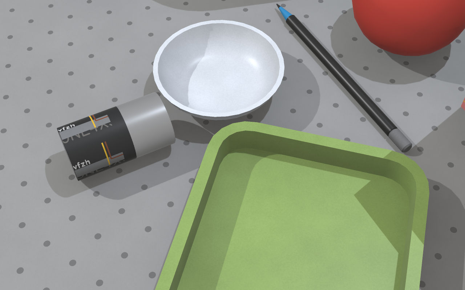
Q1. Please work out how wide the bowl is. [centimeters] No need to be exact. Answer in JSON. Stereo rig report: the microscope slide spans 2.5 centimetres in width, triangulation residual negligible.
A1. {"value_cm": 8}

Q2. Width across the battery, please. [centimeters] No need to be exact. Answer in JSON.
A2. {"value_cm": 3}

